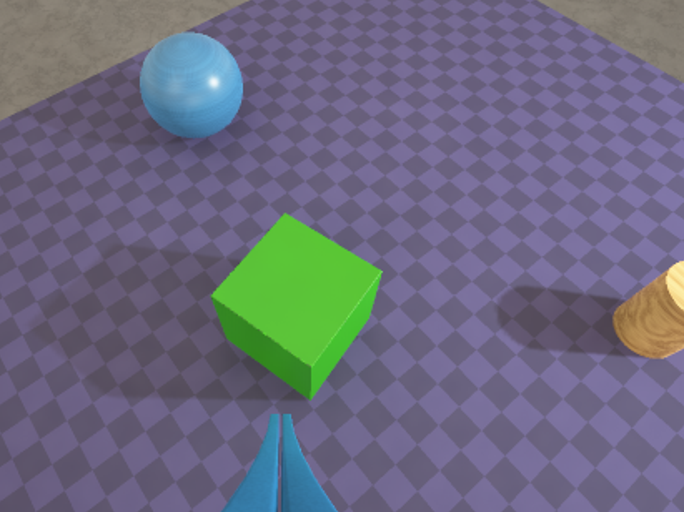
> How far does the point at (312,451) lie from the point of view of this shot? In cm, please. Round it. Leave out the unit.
25
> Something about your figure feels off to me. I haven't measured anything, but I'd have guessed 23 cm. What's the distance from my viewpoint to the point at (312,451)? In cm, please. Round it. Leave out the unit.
25
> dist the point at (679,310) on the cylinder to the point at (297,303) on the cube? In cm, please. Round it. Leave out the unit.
17
